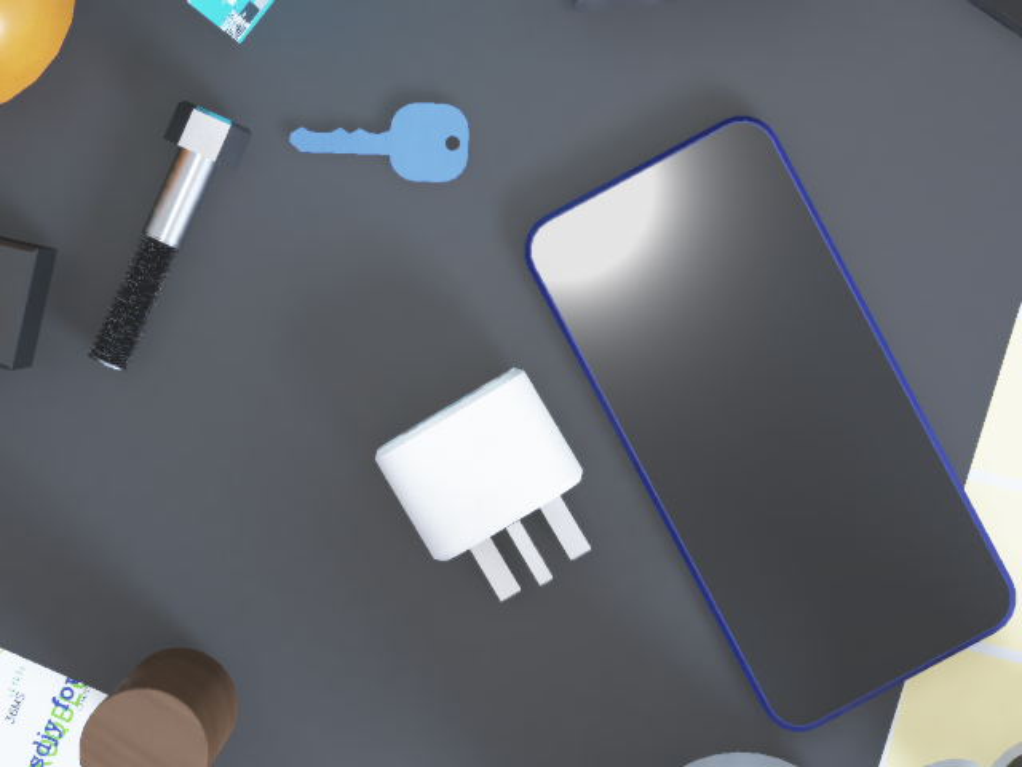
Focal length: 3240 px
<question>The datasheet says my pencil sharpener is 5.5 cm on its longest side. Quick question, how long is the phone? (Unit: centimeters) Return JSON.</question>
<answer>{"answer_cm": 16}</answer>
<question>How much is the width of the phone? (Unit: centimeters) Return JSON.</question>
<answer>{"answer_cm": 8}</answer>
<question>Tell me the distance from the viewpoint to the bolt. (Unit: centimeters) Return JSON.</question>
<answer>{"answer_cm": 87}</answer>
